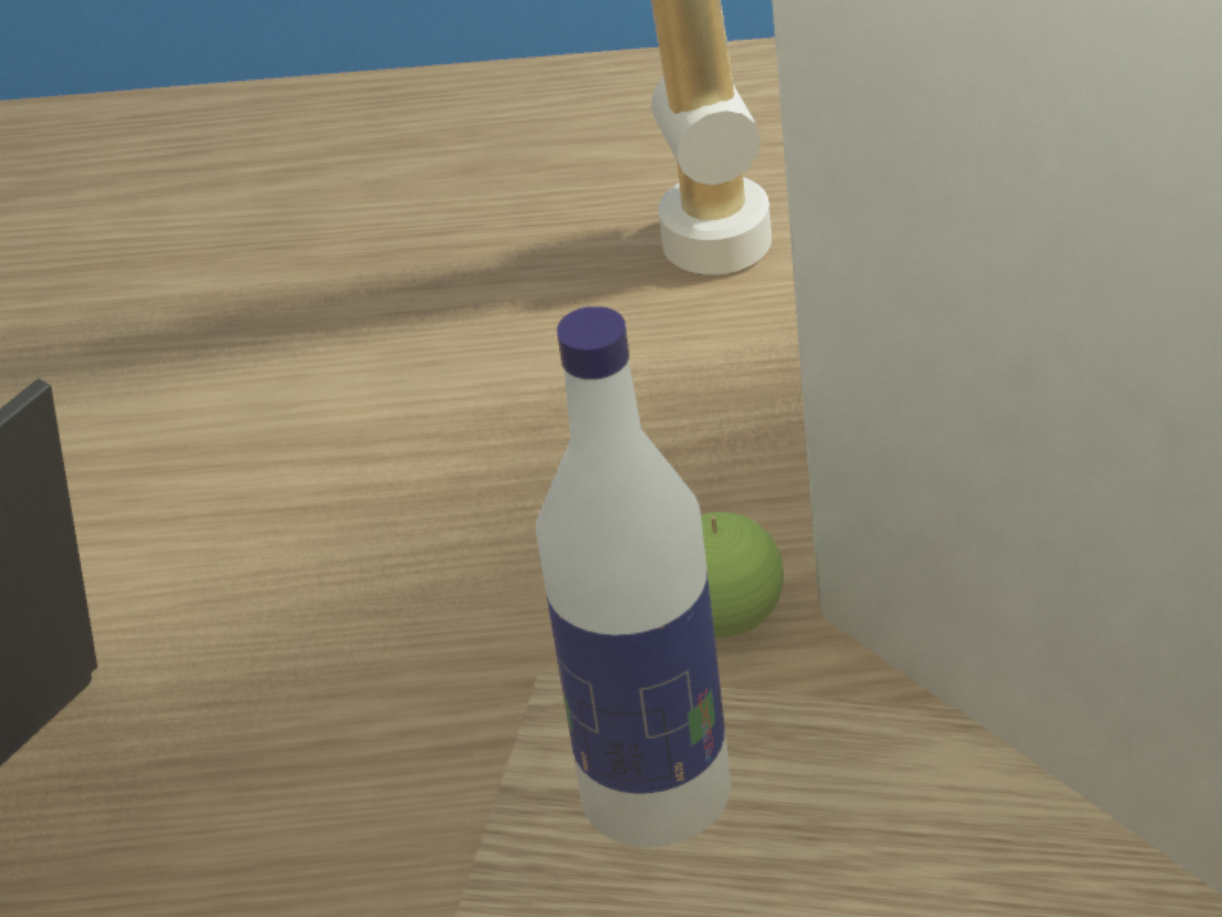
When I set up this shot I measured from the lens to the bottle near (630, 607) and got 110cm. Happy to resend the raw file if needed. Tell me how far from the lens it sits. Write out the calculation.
Distance = 110.0 cm (from the question)
So the depth is 110.0 cm.
